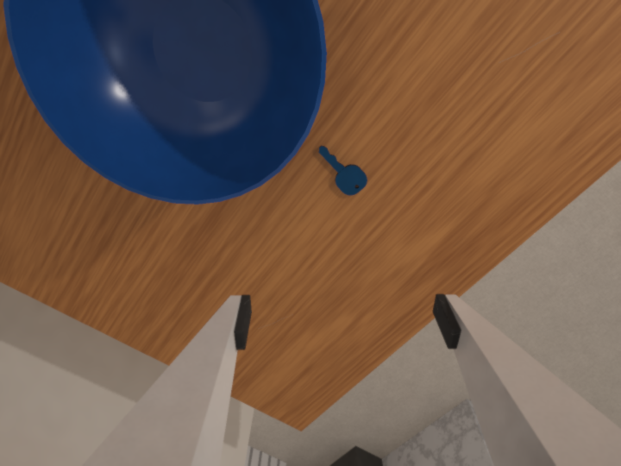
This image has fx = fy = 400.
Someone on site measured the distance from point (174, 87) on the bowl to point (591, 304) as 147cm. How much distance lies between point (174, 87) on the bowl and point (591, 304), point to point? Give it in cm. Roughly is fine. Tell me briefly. Based on your figure, 147cm.
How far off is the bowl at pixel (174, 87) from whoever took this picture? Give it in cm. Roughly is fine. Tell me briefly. Depth: 37cm.
